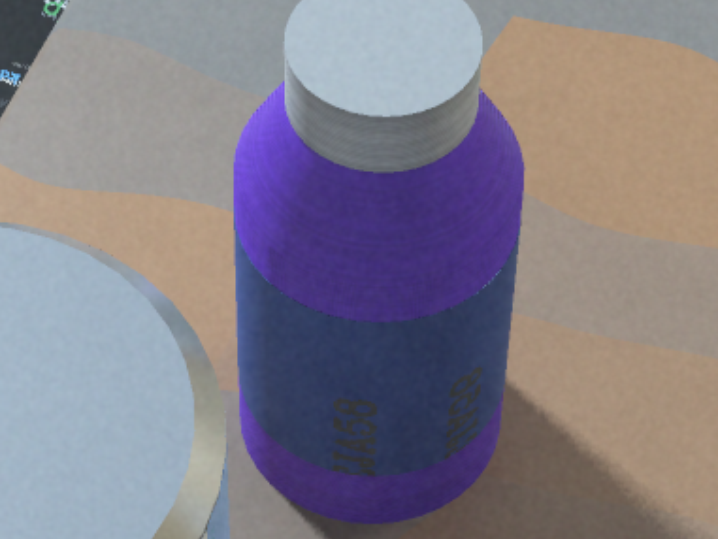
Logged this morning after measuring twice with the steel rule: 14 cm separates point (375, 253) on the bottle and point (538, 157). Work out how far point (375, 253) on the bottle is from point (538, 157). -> 14 cm
